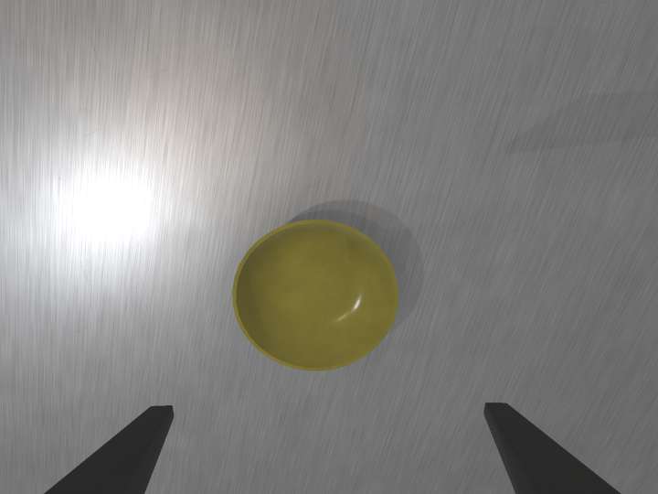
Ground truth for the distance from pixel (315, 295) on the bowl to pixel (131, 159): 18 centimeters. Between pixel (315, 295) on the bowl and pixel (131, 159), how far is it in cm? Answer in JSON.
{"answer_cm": 18}

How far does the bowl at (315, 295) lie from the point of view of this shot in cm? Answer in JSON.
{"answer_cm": 35.4}

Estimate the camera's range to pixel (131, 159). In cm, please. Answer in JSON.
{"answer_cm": 32}

